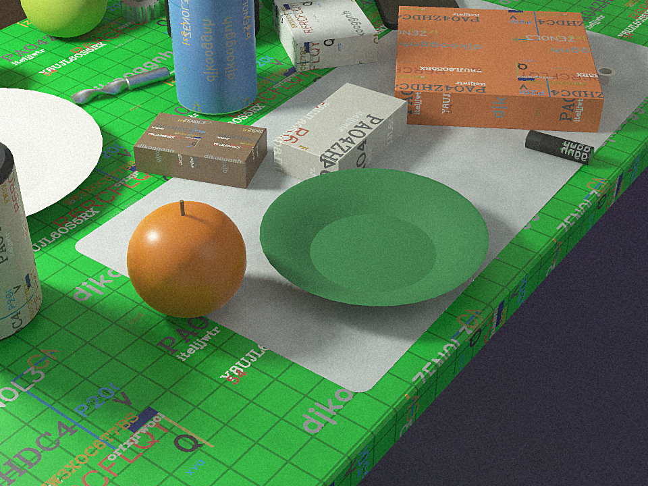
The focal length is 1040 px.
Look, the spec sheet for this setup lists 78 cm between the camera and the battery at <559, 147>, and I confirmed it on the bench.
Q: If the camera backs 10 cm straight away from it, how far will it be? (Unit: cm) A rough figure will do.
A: 88 cm.
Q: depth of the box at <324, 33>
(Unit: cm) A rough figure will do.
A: 89 cm.
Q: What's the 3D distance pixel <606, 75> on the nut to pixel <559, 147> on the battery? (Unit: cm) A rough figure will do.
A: 13 cm.
